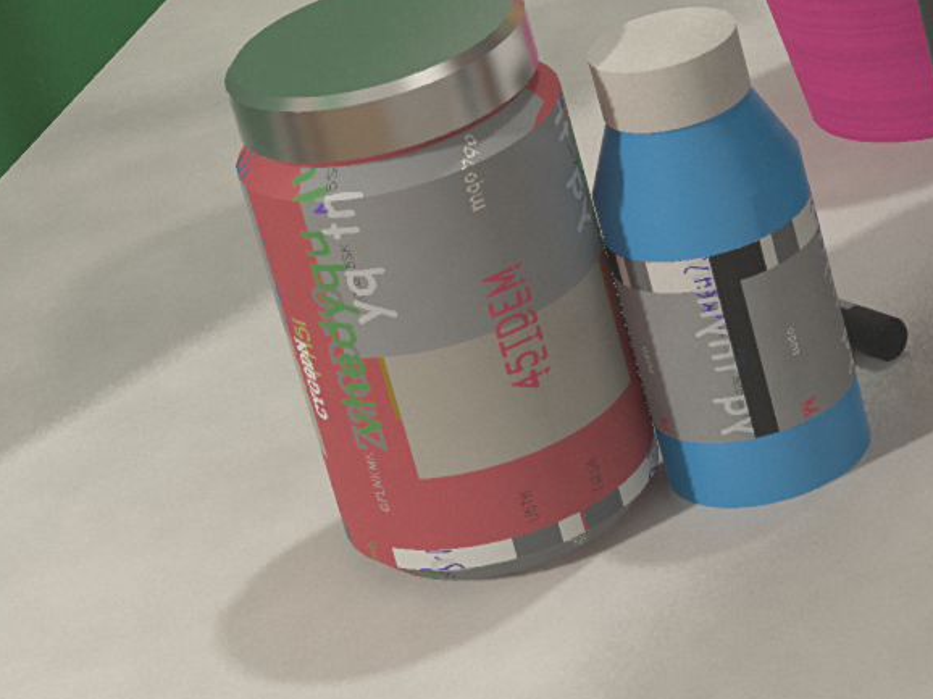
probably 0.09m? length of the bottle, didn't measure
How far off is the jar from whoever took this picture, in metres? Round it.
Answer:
0.9
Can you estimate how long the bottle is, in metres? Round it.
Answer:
0.1
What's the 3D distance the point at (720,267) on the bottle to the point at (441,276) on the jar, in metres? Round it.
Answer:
0.06
